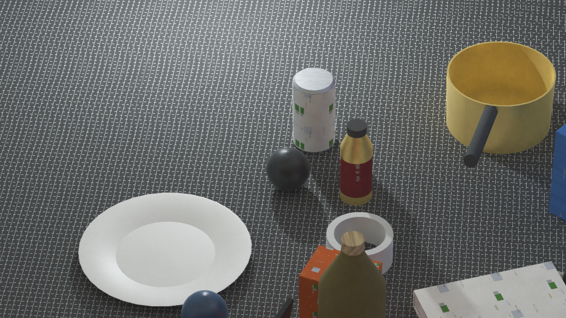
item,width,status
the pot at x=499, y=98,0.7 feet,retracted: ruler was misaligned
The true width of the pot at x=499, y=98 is 0.5 feet.
